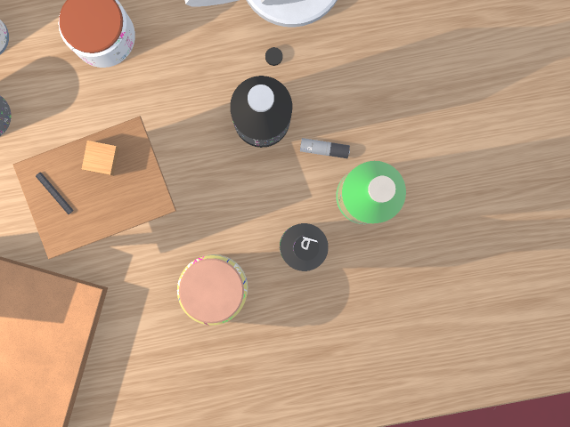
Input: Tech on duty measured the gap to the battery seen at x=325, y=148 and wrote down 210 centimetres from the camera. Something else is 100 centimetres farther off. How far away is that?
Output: 310 centimetres
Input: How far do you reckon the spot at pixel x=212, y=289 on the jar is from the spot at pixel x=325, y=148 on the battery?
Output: 28 centimetres
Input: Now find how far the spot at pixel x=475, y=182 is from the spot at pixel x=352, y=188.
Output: 30 centimetres
